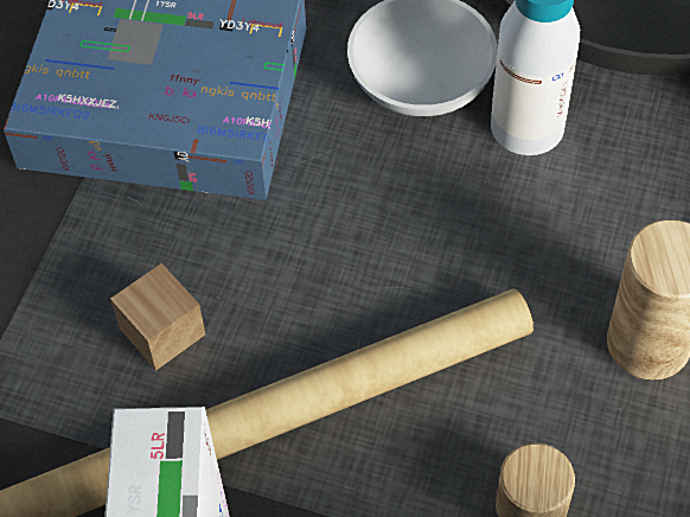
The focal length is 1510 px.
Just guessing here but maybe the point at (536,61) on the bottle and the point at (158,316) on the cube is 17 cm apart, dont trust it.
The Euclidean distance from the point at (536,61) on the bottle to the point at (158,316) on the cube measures 23.5 cm.
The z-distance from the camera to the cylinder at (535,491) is 70.9 cm.
